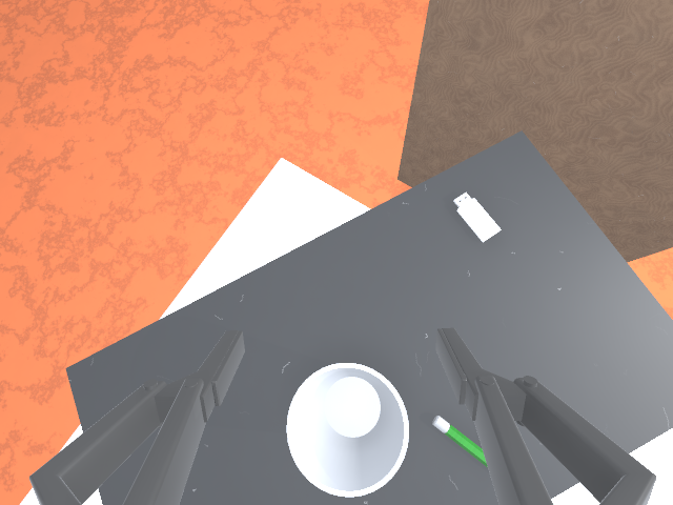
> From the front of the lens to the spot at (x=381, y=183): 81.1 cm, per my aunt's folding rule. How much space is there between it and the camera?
81.1 cm.
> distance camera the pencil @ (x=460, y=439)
Approximately 21.1 cm.
